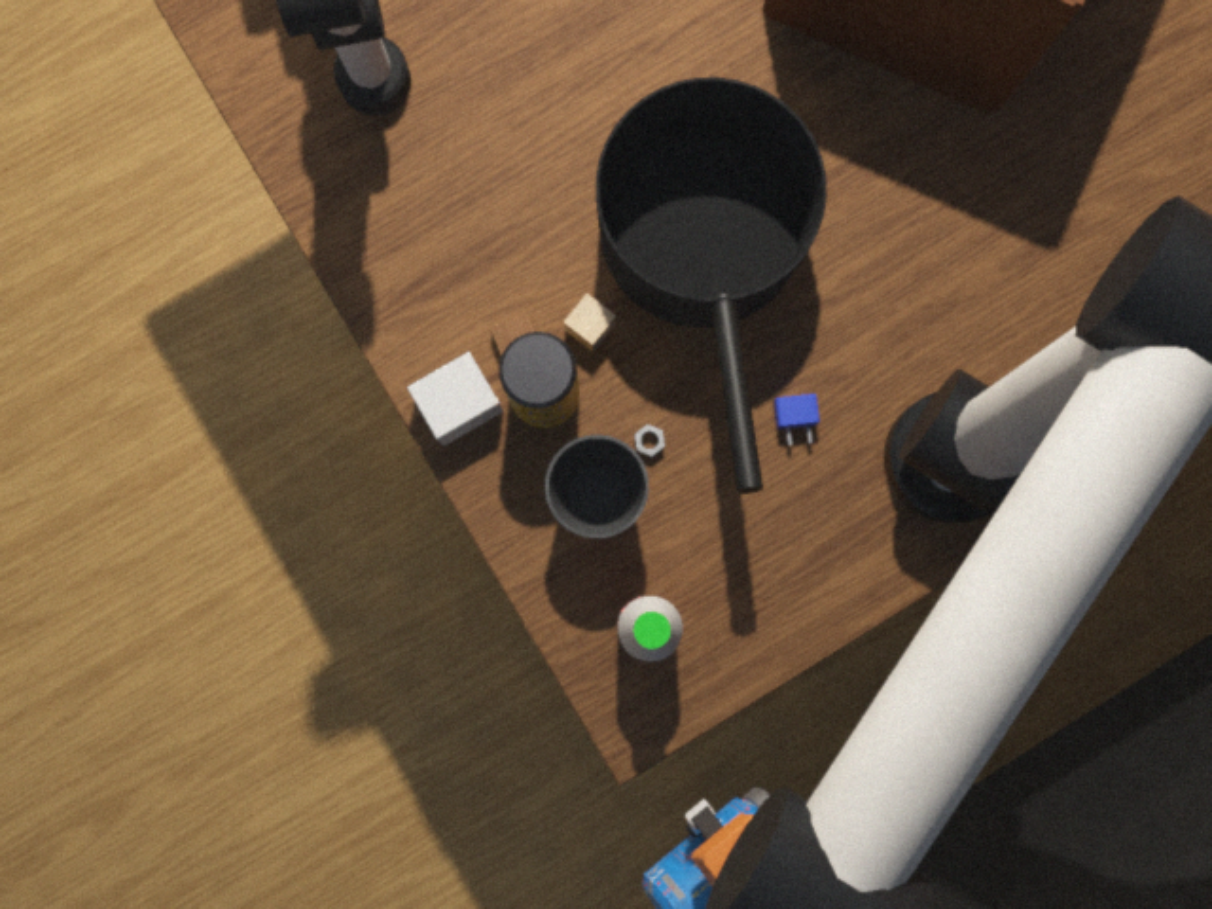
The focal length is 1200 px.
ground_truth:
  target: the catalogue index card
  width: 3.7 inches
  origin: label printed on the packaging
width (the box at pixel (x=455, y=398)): 2.5 inches
